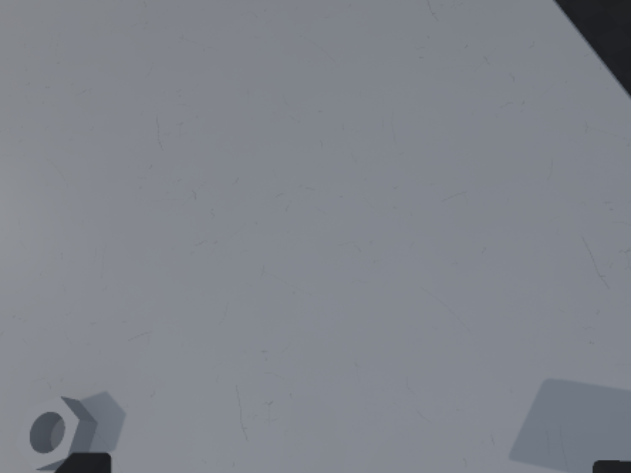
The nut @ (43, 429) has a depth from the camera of 25 centimeters.
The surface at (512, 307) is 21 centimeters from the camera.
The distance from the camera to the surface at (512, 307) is 21 centimeters.
